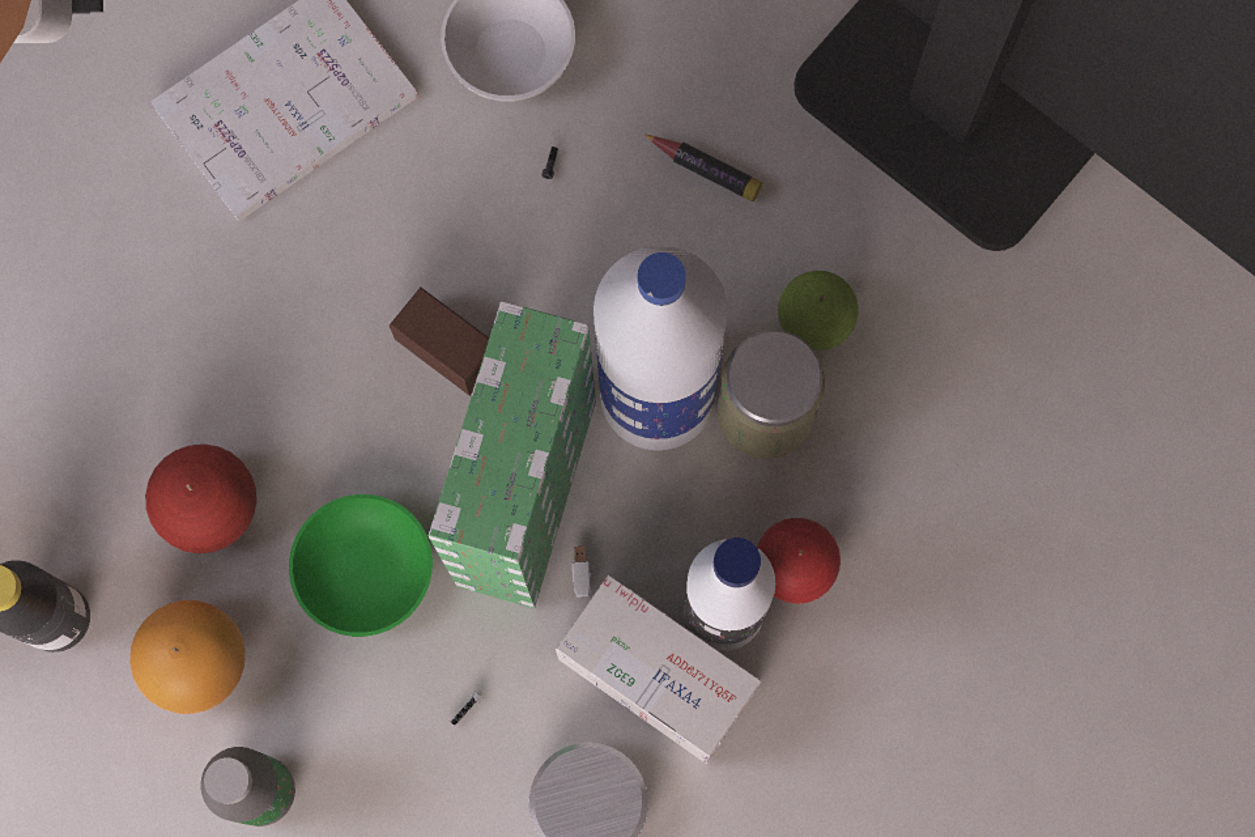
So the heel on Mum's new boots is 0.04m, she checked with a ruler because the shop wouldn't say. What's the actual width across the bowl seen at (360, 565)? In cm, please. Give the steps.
Distance from the camera ≈ 157.7 cm
Edge pixels: (289, 565), (432, 565)
Size in the image = 432 − 289 = 143 px
Focal length ≈ 2130 px
True size = distance from the camera × size in the image ÷ focal length = 157.7 × 143 ÷ 2130 = 10.6 cm
